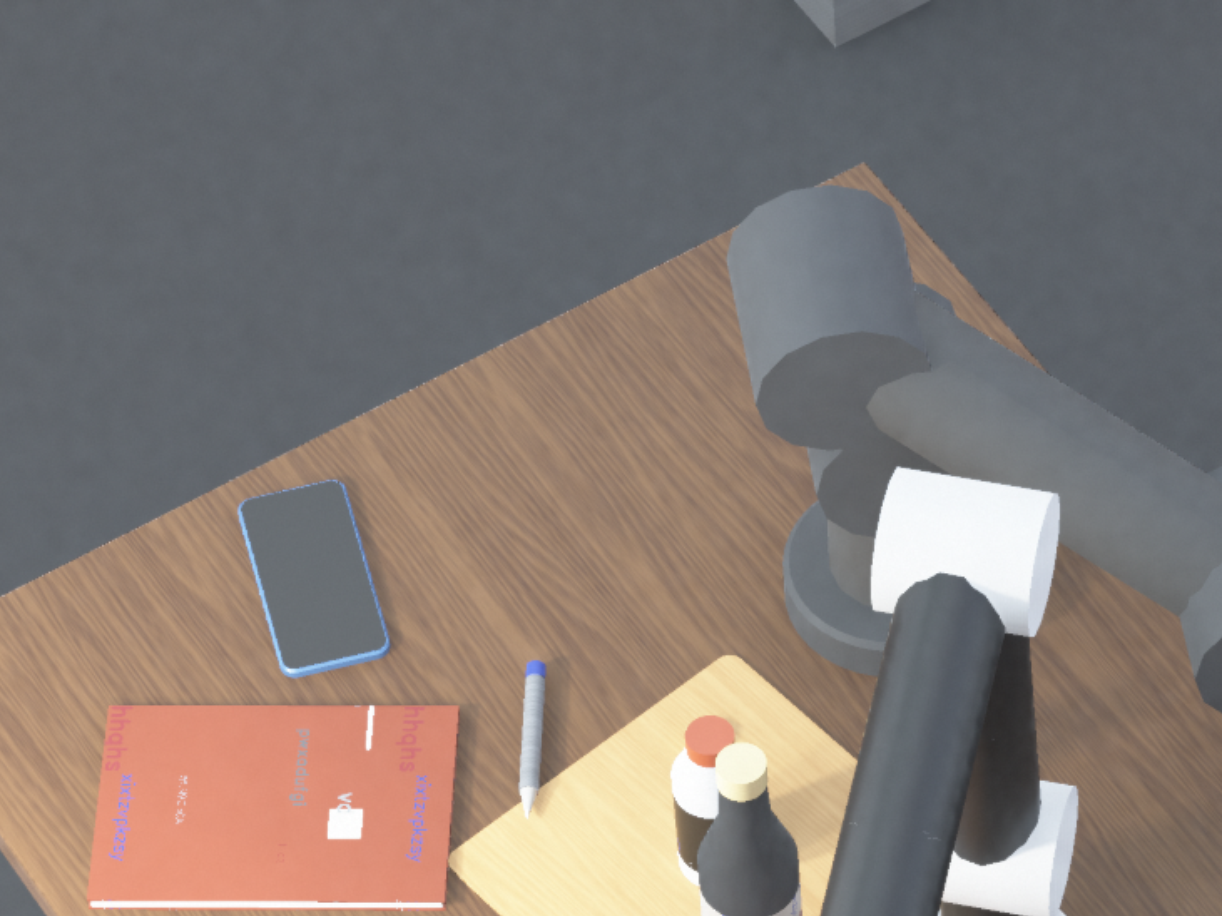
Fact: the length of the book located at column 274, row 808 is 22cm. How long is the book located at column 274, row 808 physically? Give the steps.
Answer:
Real size = 22.0 cm (as stated)
So the length is 22.0 cm.
